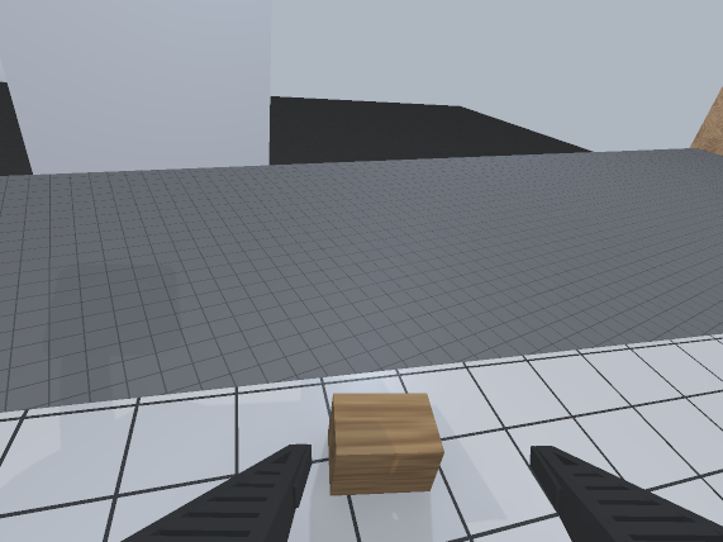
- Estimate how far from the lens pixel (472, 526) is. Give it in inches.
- 5.2 inches
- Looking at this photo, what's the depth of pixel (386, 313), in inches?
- 8.8 inches
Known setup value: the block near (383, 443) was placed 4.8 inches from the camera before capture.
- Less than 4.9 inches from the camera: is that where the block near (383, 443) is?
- yes
